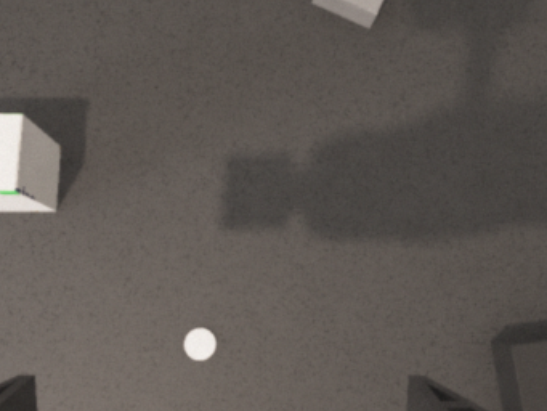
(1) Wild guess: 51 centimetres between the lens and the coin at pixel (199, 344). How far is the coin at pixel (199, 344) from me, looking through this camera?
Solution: 33 centimetres.
